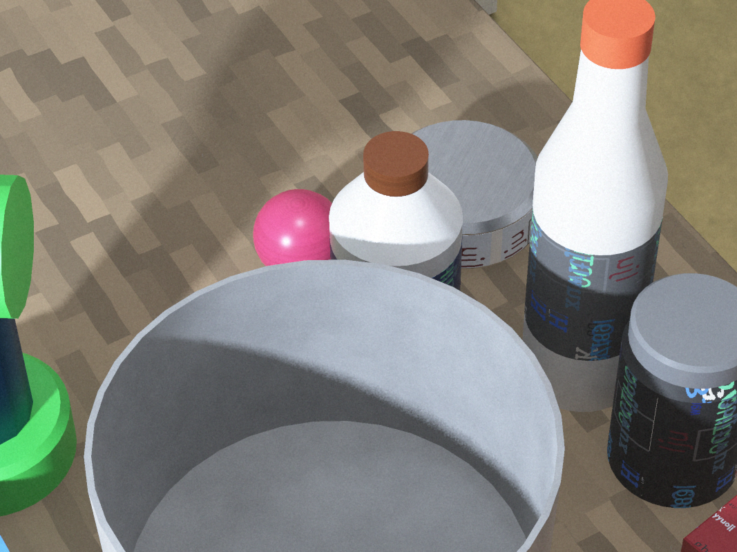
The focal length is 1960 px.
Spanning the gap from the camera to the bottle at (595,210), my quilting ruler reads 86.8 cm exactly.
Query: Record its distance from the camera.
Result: 86.8 cm
